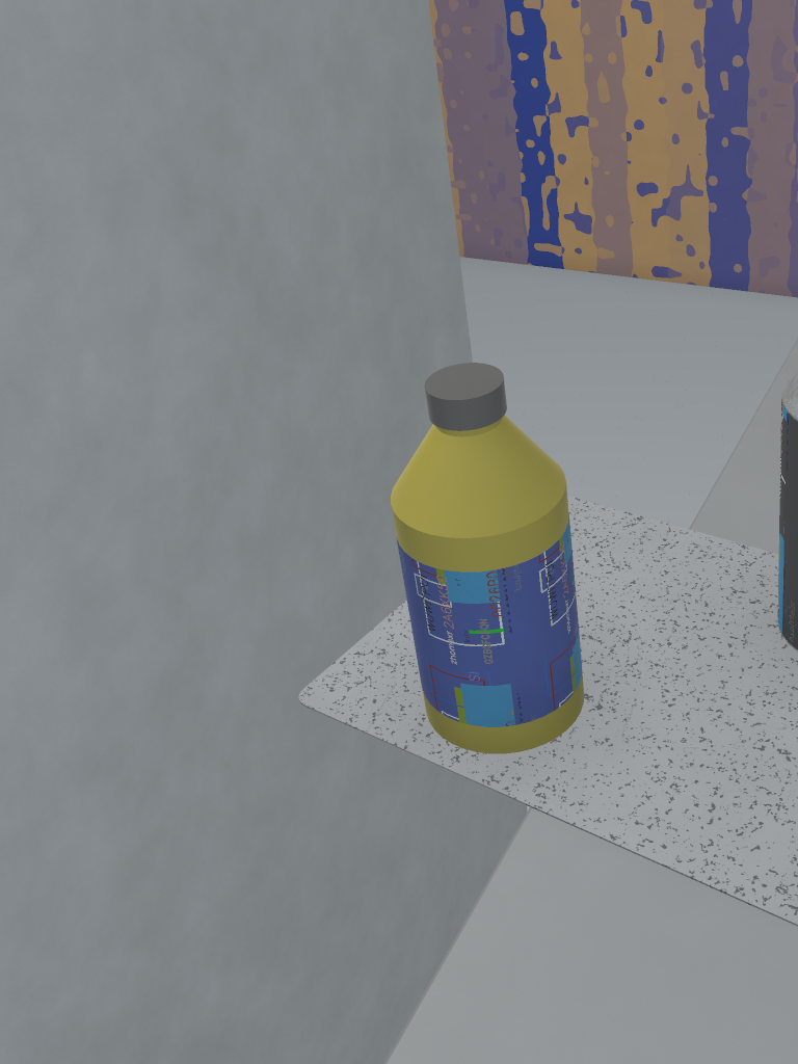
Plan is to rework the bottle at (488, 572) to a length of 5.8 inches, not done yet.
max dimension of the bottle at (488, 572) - 6.5 inches
